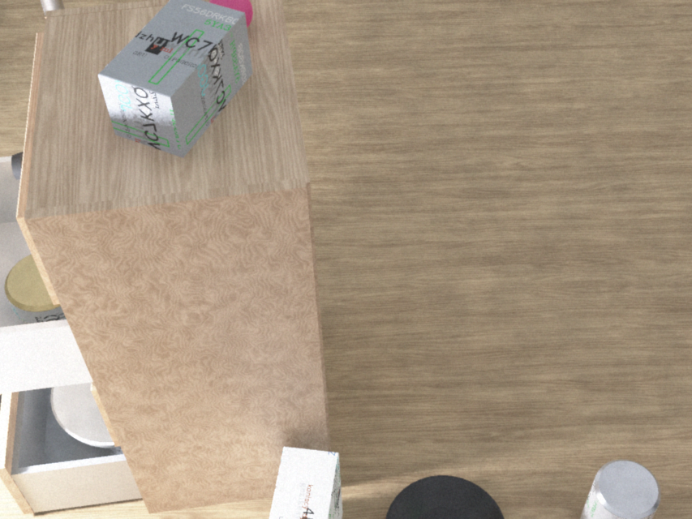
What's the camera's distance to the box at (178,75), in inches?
31.1

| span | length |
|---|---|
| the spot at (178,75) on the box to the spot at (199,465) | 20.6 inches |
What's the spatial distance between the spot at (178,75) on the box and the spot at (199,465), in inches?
20.6

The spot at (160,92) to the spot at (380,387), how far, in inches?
25.7

